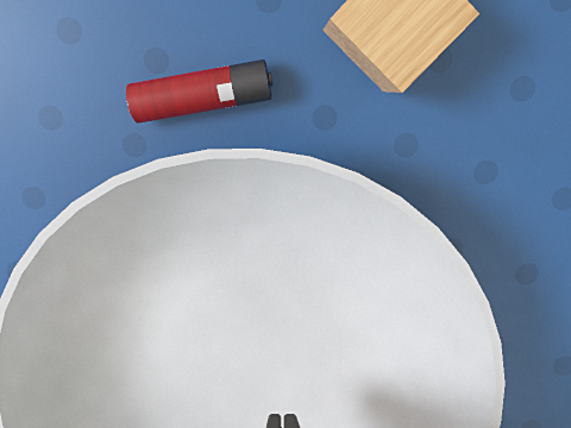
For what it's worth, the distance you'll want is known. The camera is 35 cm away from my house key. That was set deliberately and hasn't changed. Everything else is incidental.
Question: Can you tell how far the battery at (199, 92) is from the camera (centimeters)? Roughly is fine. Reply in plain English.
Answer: It's roughly 17 cm from the lens.

